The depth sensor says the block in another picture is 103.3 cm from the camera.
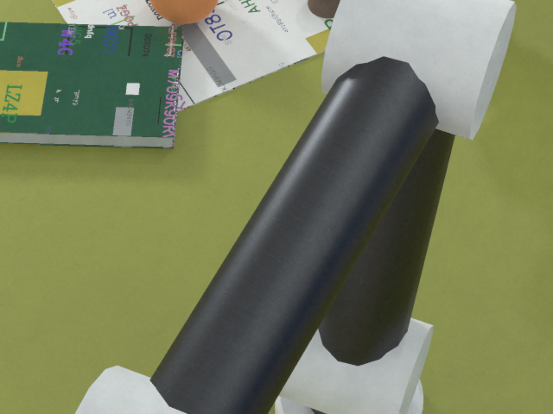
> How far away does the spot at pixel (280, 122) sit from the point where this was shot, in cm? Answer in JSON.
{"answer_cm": 141.1}
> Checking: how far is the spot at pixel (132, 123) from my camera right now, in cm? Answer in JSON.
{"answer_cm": 138}
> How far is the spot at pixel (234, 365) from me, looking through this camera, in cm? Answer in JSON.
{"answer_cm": 83.1}
